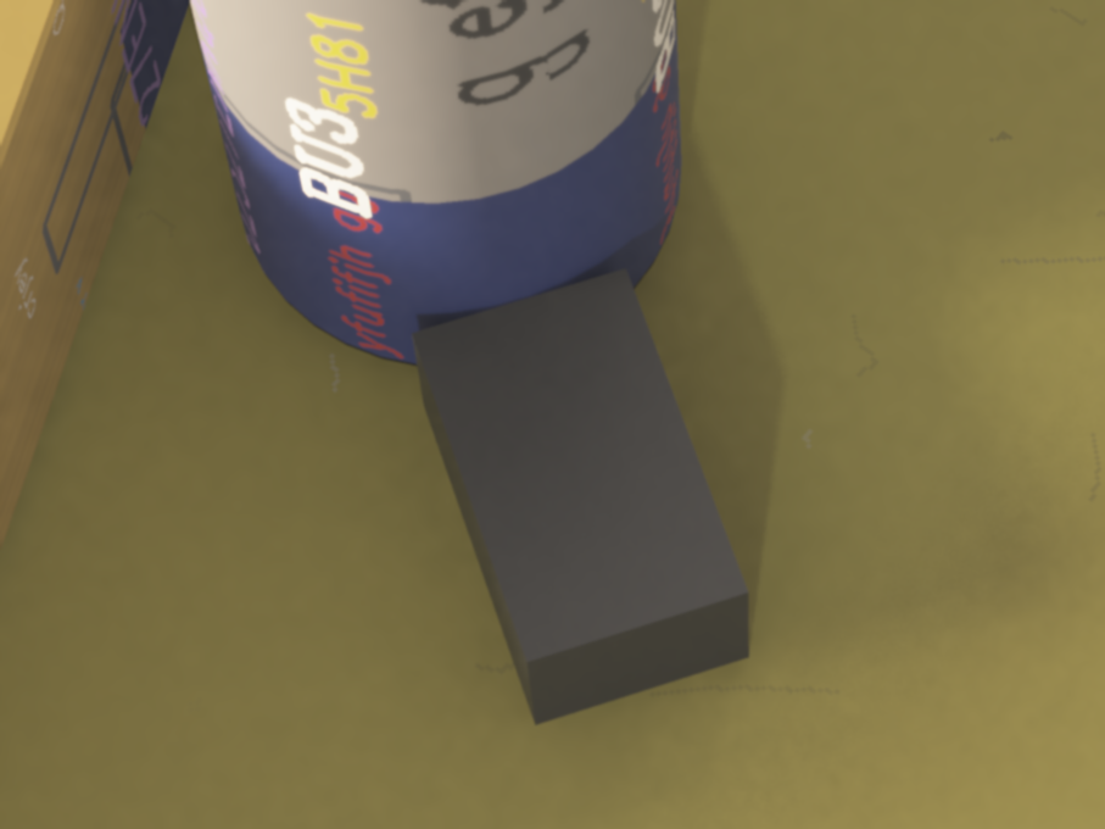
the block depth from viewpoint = 22.4 in
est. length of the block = 2.3 in
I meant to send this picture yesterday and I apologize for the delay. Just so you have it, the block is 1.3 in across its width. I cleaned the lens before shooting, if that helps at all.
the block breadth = 1.3 in
